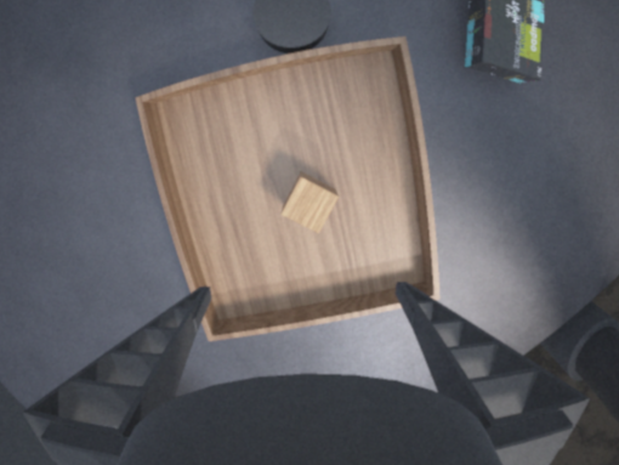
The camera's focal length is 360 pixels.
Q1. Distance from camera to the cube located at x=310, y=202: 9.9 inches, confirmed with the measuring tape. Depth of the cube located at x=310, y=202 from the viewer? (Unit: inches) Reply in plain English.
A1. Relative to the camera, the cube located at x=310, y=202 sits at a depth of 9.9 inches.

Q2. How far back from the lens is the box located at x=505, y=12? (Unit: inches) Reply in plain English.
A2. The depth of the box located at x=505, y=12 is 8.2 inches.

